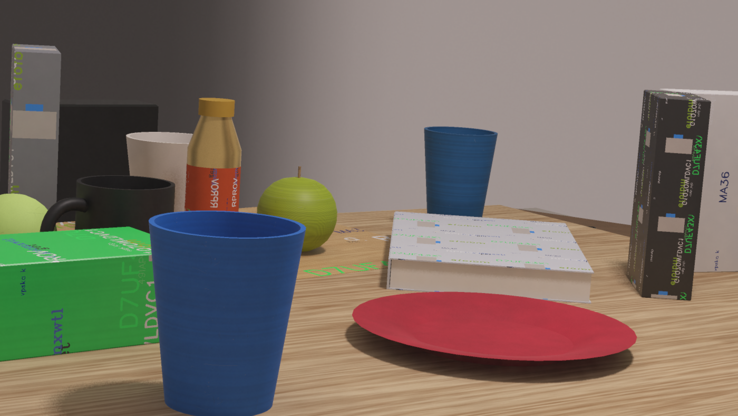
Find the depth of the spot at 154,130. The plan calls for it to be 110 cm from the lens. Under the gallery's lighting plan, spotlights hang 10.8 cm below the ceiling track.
Roughly 303 cm.

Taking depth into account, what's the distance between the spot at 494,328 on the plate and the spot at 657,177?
Roughly 23.2 cm.

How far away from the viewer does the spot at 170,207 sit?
Roughly 111 cm.

